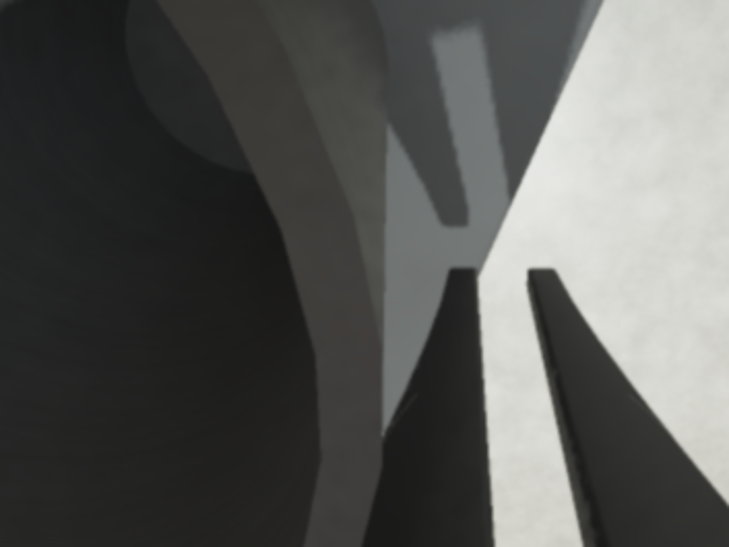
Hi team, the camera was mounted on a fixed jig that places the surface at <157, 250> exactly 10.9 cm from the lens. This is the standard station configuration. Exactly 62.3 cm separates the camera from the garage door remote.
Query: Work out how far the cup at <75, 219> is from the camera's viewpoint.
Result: about 10.6 cm
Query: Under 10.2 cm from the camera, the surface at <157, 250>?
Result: no
